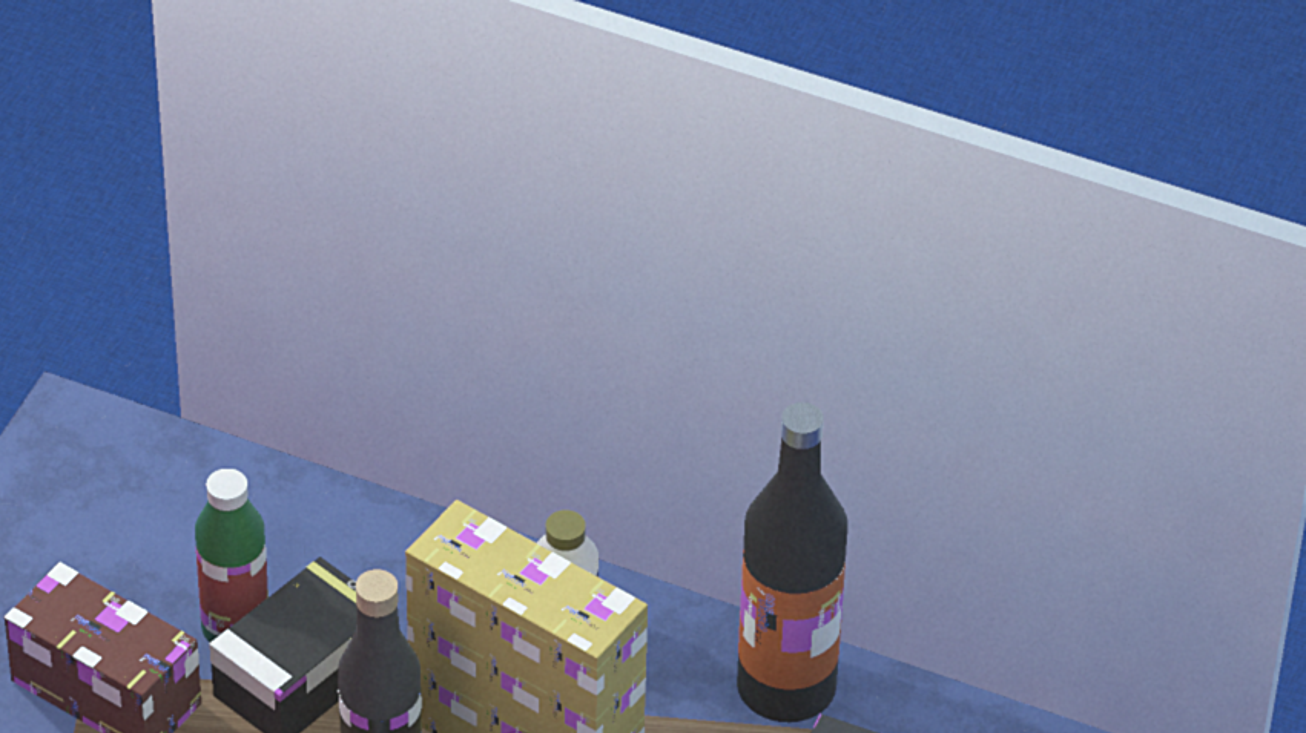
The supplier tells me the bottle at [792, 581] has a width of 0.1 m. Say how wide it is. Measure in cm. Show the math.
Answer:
Physical size ~ 10.0 cm (given)
Answer: 10.0 cm
